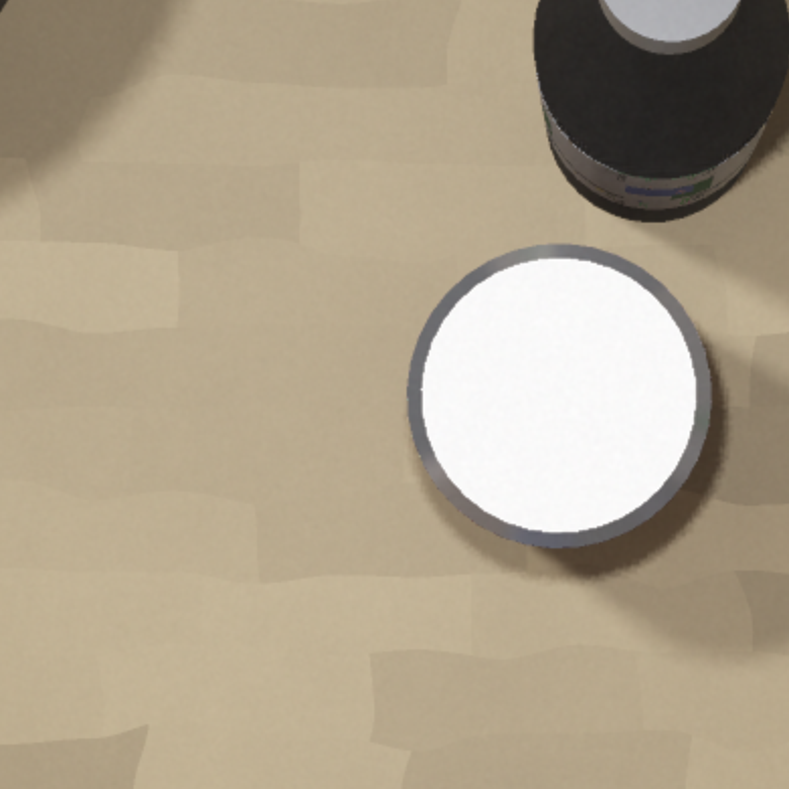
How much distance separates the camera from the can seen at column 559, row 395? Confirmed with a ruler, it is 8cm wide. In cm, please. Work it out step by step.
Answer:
Physical span = 8.0 cm (as stated)
Opposite edges: (452, 502), (666, 288)
Span in the image = √((666 − 452)² + (502 − 288)²) = 303 px
Focal length ≈ 2800 px
Distance from the camera = focal length × physical span / span in the image = 2800 × 8.0 / 303 = 73.9 cm
